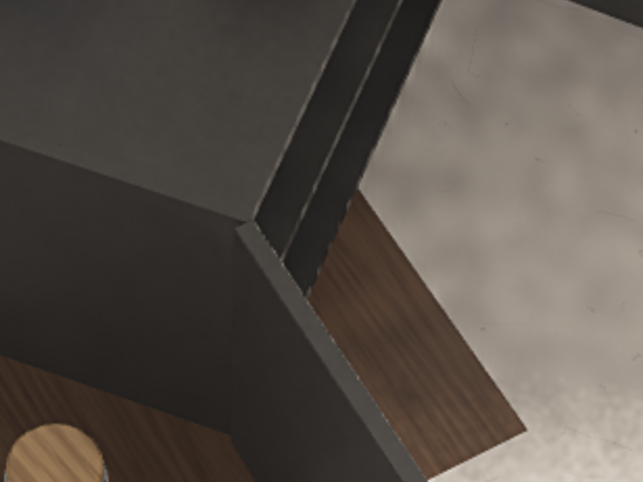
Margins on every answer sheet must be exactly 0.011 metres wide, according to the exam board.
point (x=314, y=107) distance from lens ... 2.1 metres
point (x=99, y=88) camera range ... 2 metres
